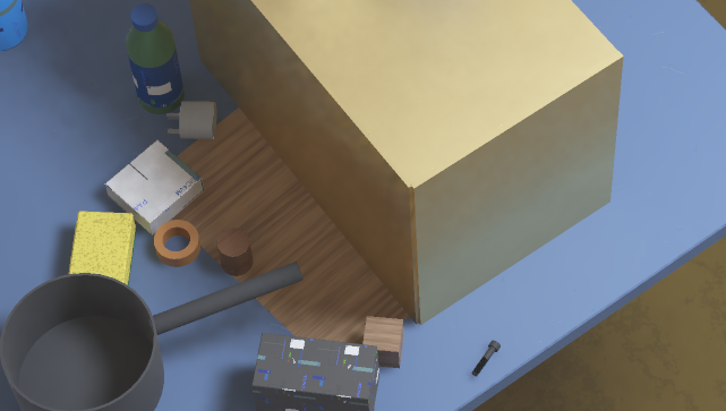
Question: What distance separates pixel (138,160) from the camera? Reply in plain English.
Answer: 2.82 m or so.

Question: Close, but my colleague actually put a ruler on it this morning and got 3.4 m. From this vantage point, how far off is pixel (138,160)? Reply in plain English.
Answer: It's 3.4 m.

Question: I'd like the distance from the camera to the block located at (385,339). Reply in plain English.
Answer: The depth is 3.23 m.

